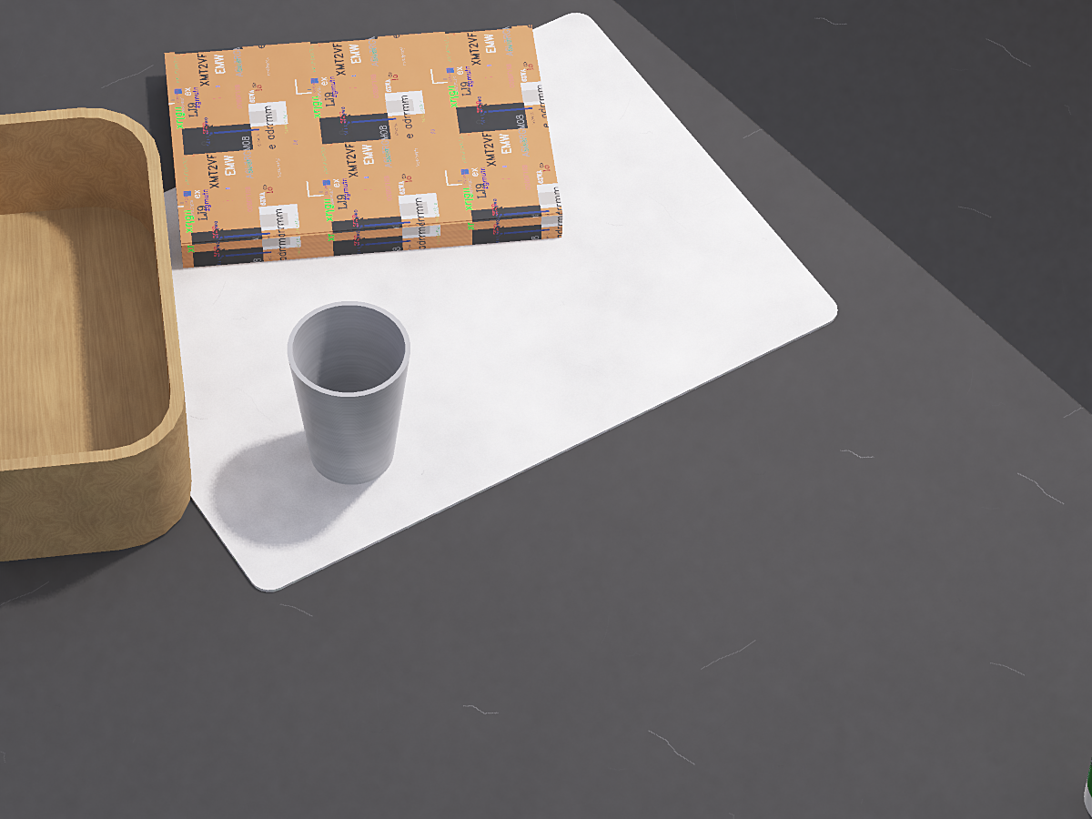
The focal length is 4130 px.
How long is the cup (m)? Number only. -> 0.11
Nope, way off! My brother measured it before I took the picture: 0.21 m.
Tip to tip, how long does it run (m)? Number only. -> 0.21
